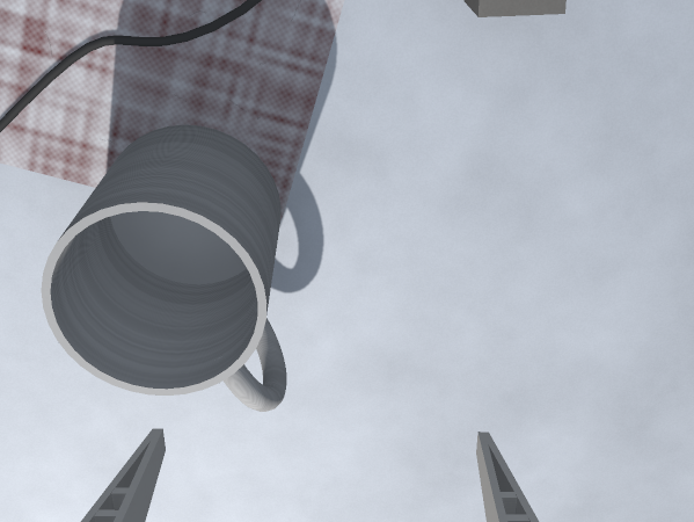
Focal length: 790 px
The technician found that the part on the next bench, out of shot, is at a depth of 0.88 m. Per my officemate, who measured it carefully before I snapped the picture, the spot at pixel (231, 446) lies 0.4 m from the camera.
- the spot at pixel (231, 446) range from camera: 0.4 m.
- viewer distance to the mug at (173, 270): 0.35 m.
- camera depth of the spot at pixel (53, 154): 0.33 m.
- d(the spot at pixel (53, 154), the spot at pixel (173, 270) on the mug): 0.07 m.
